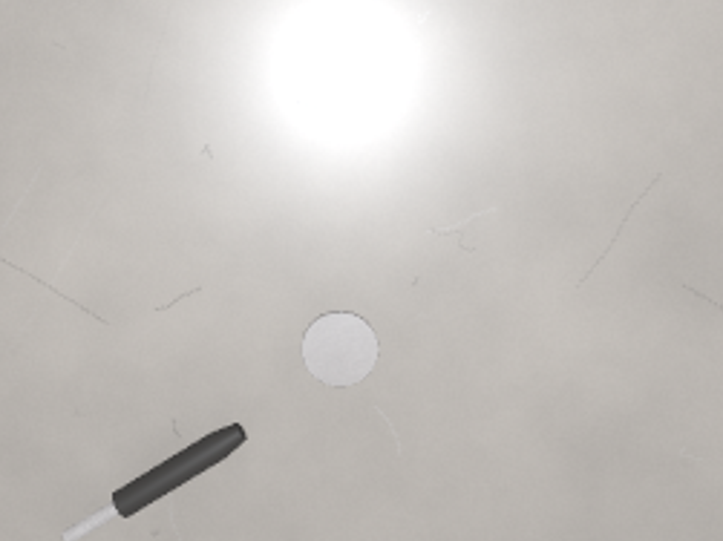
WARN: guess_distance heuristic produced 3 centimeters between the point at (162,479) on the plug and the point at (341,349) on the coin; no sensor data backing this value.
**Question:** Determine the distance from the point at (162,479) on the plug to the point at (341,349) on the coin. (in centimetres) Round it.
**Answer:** Roughly 6 centimeters.

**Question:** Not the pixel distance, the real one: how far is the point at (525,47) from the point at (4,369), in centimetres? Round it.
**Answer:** Somewhere around 15 centimeters.

